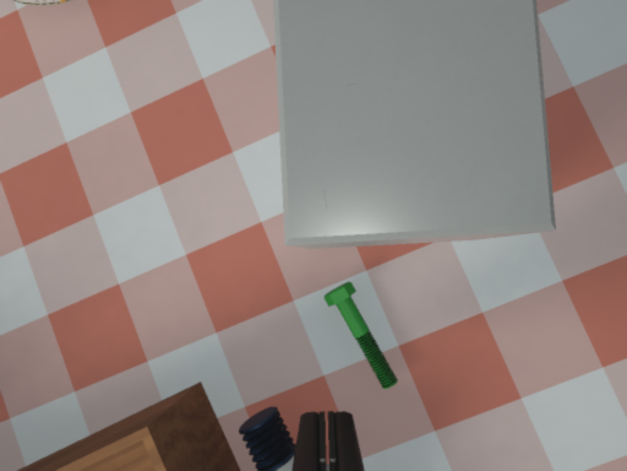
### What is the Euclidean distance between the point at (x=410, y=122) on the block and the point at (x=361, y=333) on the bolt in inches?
Roughly 2.9 inches in a straight line.

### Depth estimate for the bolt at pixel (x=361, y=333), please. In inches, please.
5.1 inches.

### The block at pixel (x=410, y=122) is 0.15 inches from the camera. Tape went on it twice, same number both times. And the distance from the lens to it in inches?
That 0.15 inches doesn't fit this picture. I'd estimate 3.3 inches.

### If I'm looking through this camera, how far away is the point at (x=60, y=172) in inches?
It's roughly 6 inches from the lens.

